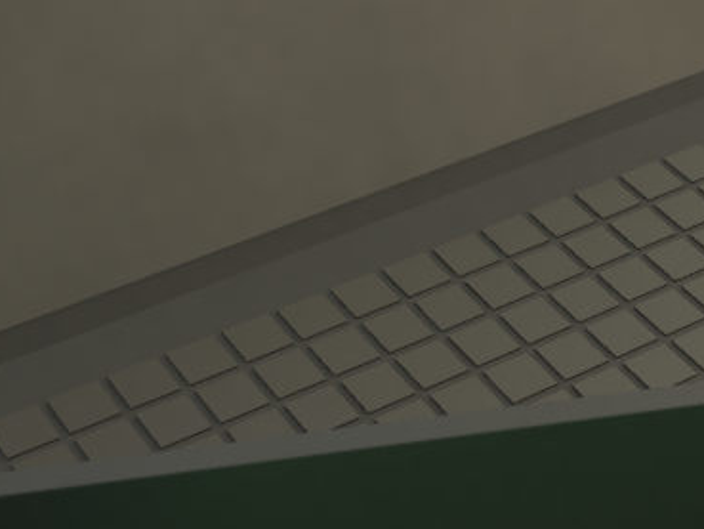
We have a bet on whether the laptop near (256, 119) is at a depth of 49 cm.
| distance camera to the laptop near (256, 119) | 61 cm |
